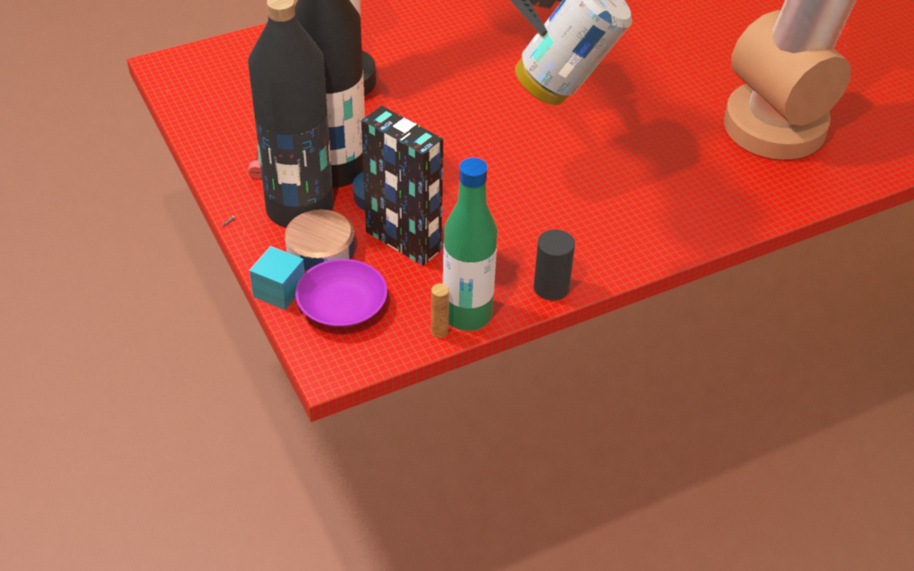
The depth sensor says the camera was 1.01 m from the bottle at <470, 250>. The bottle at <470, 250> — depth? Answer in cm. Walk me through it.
Depth = 101.0 cm (from the question)
No estimate is needed, so the answer is 101.0 cm.
